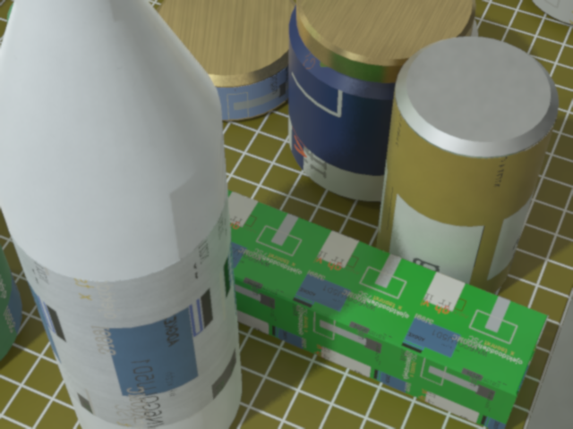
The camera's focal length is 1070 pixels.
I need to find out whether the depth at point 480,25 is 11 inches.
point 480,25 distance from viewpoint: 24.6 inches
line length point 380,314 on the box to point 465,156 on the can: 3.4 inches
